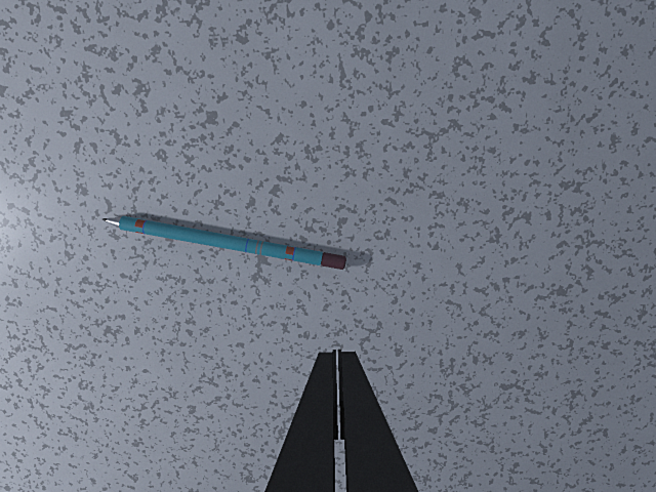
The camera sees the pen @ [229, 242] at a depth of 23.2 centimeters.
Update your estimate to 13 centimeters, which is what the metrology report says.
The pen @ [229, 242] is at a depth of 13 centimeters.
